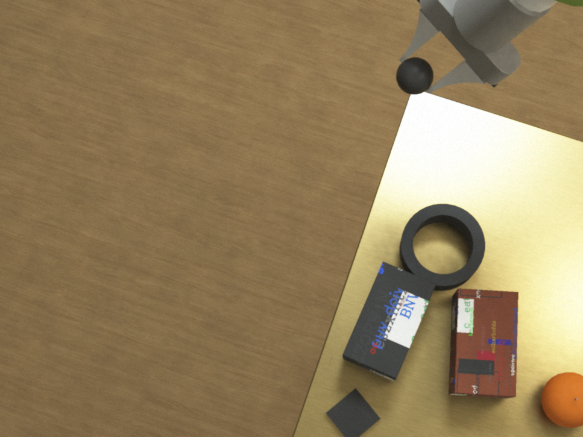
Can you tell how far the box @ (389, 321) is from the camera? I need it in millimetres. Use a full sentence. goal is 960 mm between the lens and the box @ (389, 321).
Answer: Relative to the camera, the box @ (389, 321) sits at a depth of 1173 mm.
